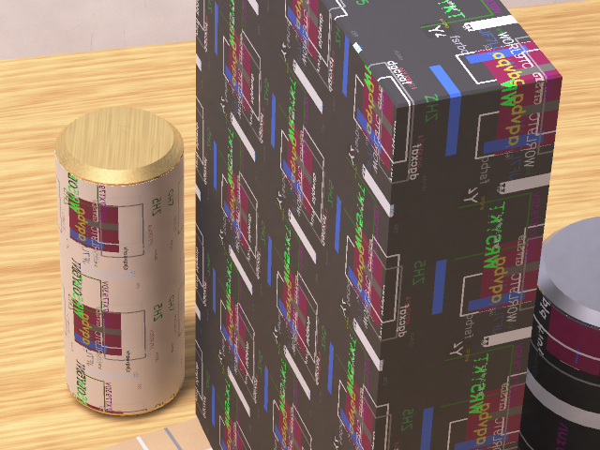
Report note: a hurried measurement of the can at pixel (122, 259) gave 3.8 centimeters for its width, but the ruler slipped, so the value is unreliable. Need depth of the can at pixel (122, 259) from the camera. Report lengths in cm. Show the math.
Real span ≈ 5.2 cm
Edge pixels: (60, 262), (184, 260)
Span in the image = √((184 − 60)² + (262 − 260)²) = 124 px
Focal length ≈ 2210 px
Distance = focal length × real span / span in the image = 2210 × 5.2 / 124 = 92.7 cm
